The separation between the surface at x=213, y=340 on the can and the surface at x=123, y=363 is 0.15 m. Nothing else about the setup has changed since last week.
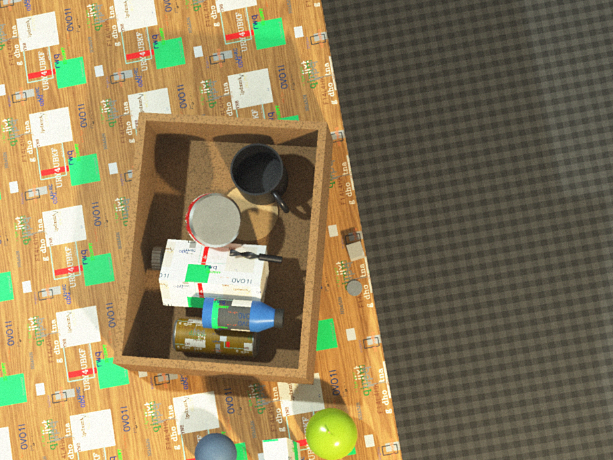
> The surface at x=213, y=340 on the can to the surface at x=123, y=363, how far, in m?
0.15
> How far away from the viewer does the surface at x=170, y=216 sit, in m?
2.42
